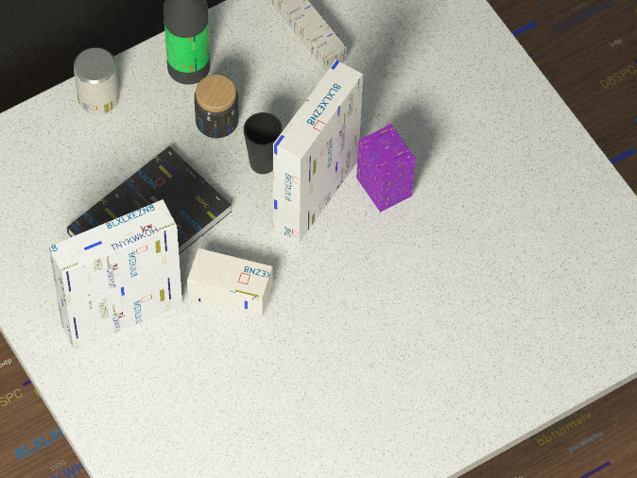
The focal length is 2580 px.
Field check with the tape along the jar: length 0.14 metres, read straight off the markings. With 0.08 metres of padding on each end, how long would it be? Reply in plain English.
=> That comes to 0.3 metres.
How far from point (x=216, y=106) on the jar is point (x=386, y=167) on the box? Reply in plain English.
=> Going straight from point (x=386, y=167) on the box to point (x=216, y=106) on the jar covers 0.4 metres.
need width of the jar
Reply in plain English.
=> The span of the jar from edge to edge is 0.09 metres.
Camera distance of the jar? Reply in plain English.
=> Seen from the camera, the jar lies at a depth of 5.53 metres.
